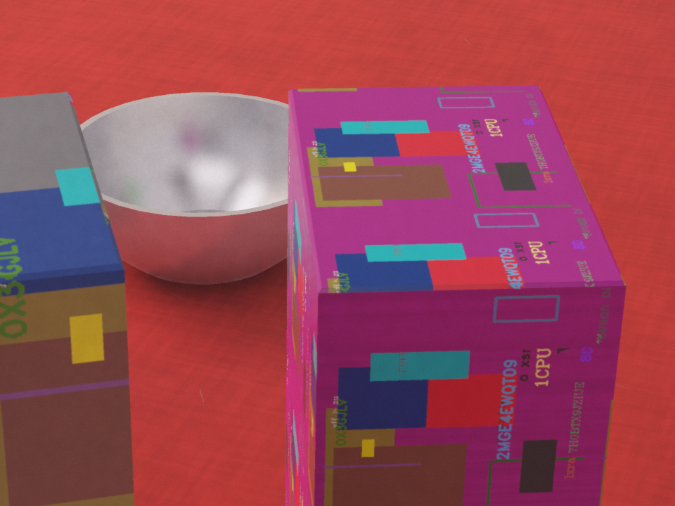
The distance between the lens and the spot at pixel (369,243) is 38.4 cm.
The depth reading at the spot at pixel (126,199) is 72.3 cm.
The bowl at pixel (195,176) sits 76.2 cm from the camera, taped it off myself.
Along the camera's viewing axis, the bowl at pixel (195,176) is 76.2 cm out.
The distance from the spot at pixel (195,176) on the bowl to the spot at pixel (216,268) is 8.6 cm.
